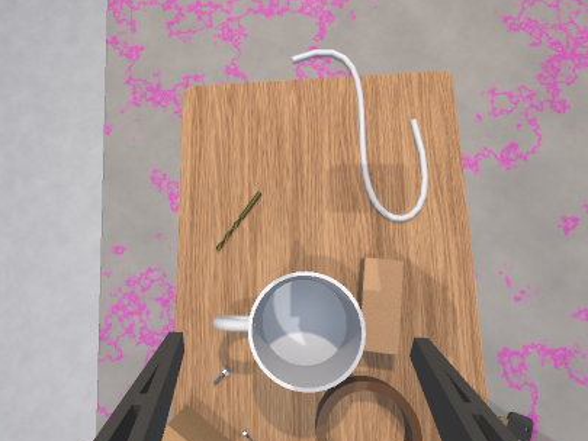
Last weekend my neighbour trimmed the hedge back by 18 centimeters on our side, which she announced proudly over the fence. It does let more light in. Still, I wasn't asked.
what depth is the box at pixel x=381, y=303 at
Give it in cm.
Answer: roughly 34.6 cm
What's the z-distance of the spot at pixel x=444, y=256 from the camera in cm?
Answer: roughly 38.5 cm
